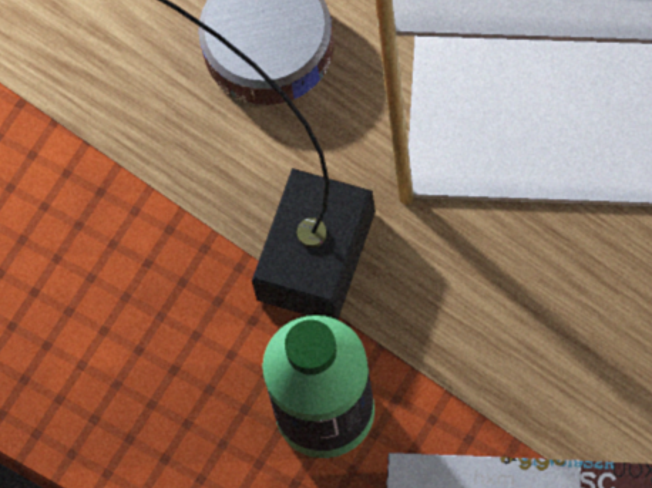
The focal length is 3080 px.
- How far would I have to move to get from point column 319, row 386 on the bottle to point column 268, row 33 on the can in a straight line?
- 0.27 m
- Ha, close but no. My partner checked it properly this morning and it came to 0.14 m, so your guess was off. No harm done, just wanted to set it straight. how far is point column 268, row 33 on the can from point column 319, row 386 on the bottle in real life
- 0.14 m
